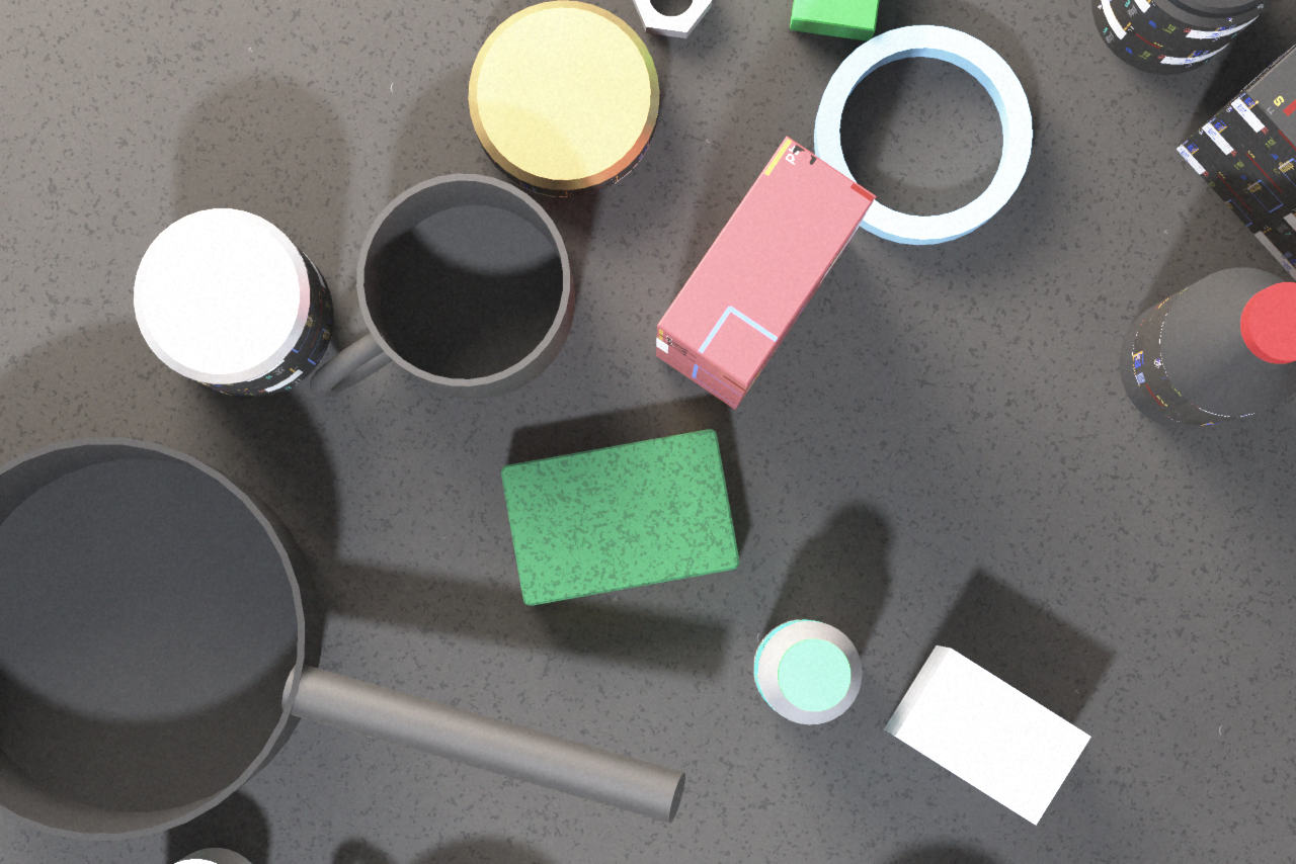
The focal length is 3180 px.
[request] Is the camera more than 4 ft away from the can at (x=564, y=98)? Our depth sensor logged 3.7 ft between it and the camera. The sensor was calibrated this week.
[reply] no
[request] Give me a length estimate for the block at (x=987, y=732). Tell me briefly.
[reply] 0.2 ft end to end.
